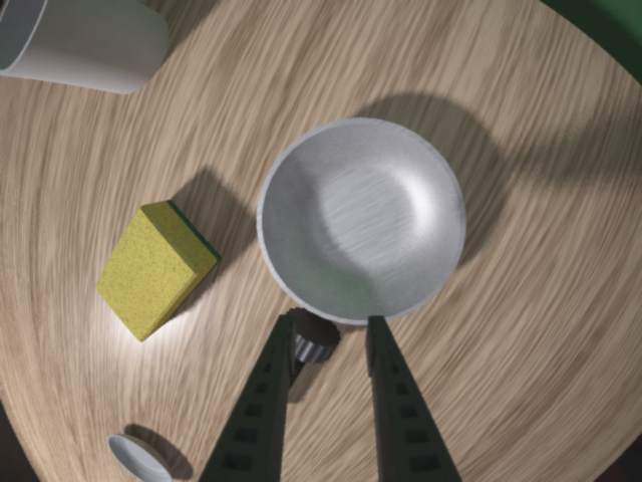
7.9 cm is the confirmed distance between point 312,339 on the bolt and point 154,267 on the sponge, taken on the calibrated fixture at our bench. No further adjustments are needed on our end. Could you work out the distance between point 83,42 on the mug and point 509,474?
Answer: 35.3 cm
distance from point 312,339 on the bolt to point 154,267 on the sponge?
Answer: 7.9 cm
